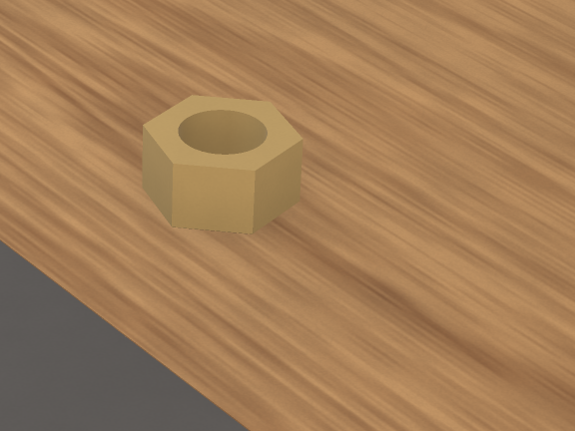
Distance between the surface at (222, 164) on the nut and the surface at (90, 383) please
8.2 cm.
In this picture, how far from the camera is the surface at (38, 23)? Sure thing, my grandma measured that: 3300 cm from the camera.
I think there's been a mix-up: it looks like 73.6 cm, not 3300 cm.
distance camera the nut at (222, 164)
62.7 cm.
